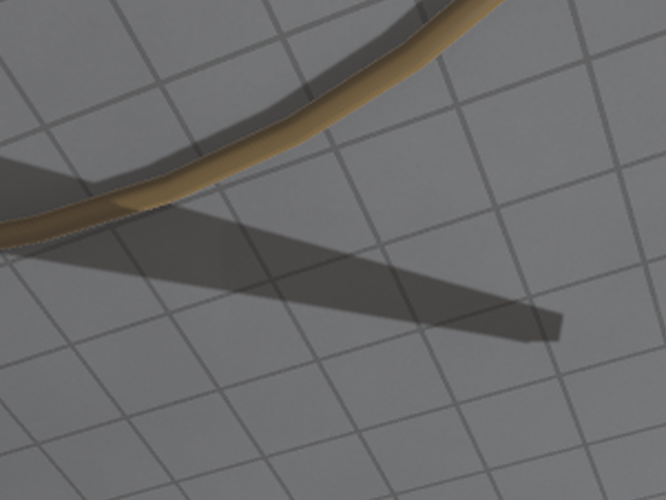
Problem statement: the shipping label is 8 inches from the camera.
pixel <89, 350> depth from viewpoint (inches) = 5.4
